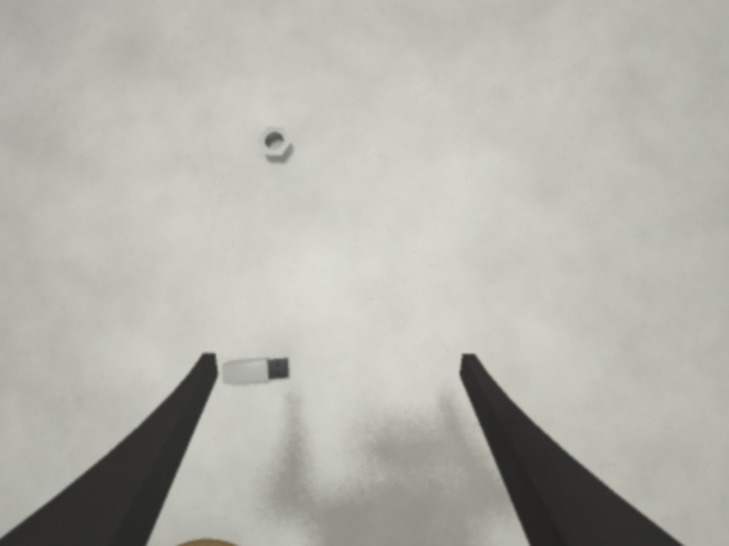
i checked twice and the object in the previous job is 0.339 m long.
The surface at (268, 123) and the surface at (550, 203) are 0.193 m apart.
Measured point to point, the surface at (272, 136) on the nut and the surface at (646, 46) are 0.255 m apart.
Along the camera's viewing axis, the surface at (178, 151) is 0.268 m out.
